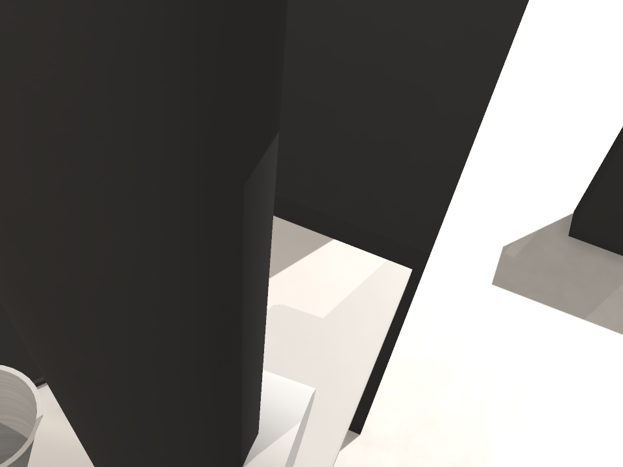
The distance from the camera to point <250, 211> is 17.3 cm.
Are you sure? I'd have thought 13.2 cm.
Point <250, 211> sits 17.3 cm from the camera.
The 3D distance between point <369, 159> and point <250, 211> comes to 67.6 cm.
